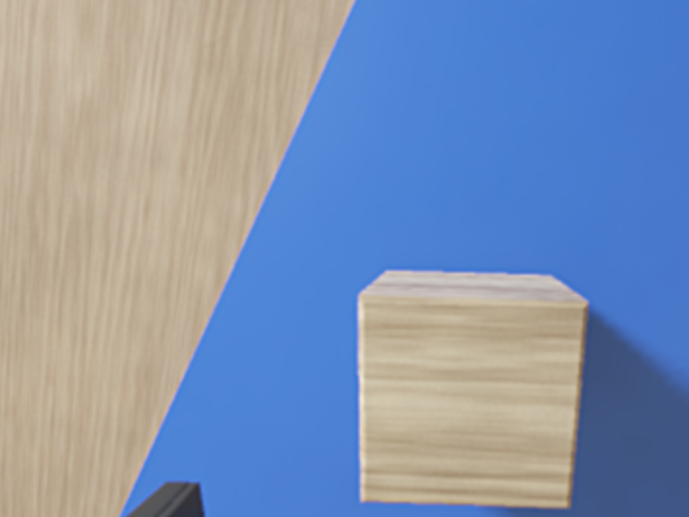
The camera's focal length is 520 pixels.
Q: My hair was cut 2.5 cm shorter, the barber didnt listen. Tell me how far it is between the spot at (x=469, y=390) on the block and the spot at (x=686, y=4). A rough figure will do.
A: 13 cm
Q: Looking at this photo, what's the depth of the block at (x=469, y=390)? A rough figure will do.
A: 12 cm
